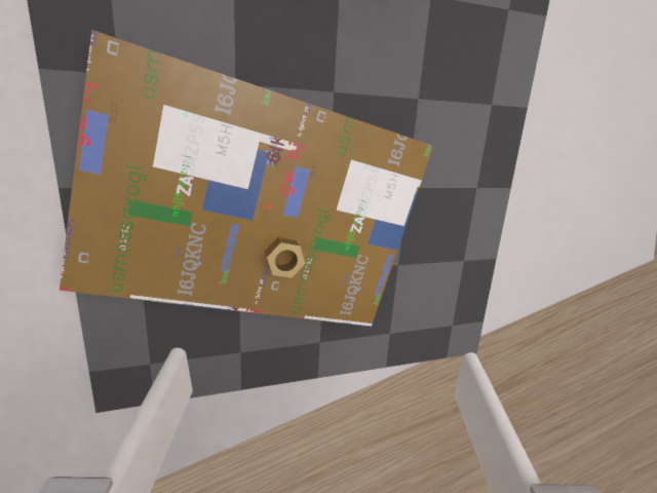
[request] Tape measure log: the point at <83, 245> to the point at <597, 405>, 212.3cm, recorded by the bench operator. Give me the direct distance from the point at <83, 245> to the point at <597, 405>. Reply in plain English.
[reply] 212.3cm
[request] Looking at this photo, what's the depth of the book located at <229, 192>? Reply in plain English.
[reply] The depth is 20.2cm.
